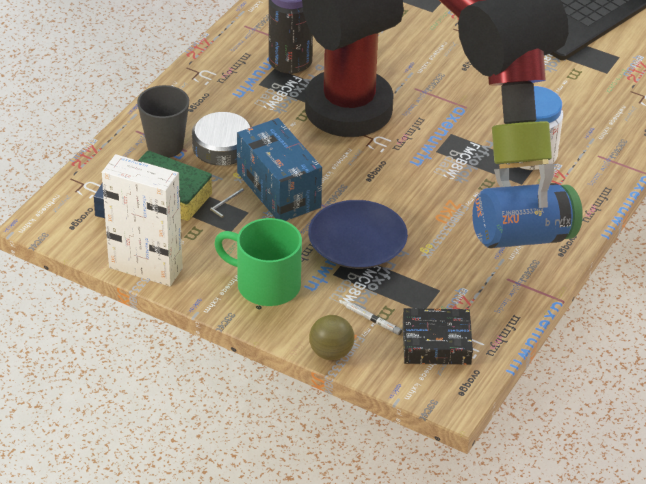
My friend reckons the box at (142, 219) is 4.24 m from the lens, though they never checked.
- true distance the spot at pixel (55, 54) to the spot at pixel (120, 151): 1.27 m
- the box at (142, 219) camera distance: 2.44 m
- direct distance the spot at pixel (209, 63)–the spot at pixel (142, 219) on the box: 0.48 m
